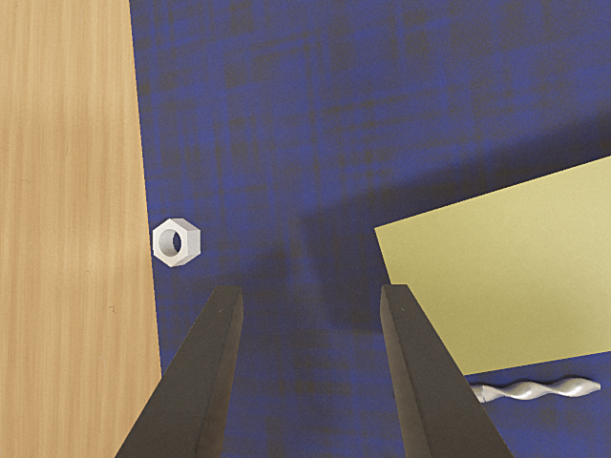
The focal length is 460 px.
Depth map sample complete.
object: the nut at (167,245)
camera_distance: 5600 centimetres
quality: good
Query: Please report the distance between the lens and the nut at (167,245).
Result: Roughly 18.5 centimetres. The 5600 centimetres figure must have the wrong number or unit.
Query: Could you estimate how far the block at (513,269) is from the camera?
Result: 10.3 centimetres
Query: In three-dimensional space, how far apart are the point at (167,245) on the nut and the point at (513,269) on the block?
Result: 13 centimetres
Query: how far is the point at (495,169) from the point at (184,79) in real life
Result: 12 centimetres
